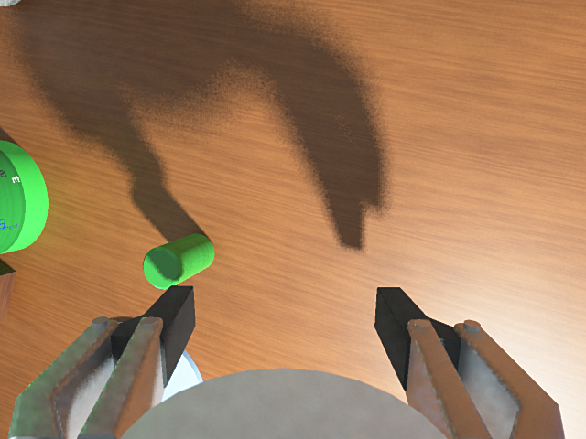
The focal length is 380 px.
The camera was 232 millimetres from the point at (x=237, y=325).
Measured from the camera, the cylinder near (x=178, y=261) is 189 millimetres away.
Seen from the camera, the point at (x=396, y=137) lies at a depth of 195 millimetres.
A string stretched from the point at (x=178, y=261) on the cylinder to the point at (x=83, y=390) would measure 86 millimetres.
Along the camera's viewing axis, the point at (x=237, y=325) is 232 millimetres out.
